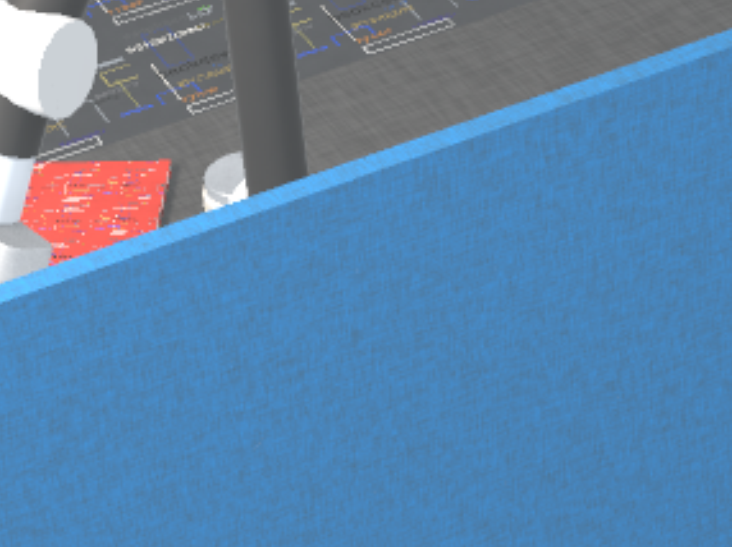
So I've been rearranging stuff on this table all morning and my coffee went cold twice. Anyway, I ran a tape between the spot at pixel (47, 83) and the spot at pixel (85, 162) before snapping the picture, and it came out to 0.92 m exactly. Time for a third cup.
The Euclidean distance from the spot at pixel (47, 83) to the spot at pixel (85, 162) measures 0.92 m.
